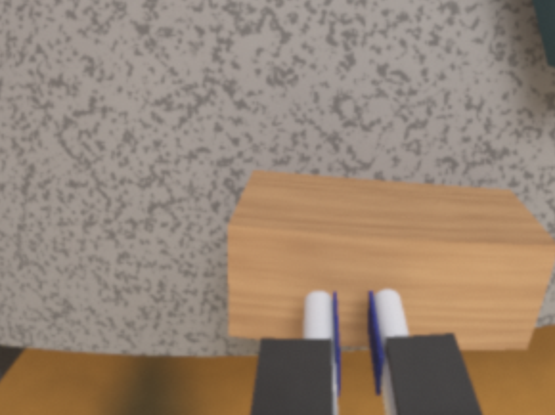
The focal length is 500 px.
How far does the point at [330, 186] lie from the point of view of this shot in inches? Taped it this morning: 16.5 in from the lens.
16.5 in

